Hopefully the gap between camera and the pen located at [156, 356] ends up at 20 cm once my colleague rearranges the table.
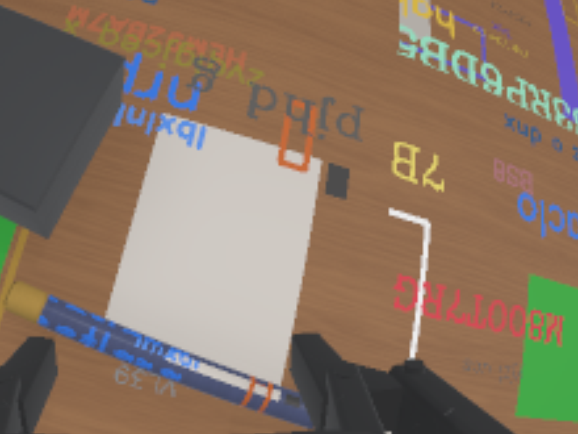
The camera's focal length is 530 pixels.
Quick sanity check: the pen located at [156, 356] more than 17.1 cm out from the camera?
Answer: No.
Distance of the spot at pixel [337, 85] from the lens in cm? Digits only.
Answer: 20.6
